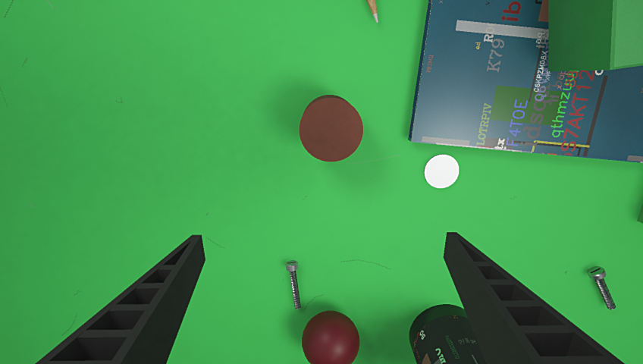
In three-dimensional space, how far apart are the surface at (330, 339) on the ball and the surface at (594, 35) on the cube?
239 mm.
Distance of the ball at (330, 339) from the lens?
275 mm.
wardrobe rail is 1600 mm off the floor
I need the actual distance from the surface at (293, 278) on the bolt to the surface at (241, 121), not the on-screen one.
121 mm.
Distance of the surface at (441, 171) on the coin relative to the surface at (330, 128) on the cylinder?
95 mm.
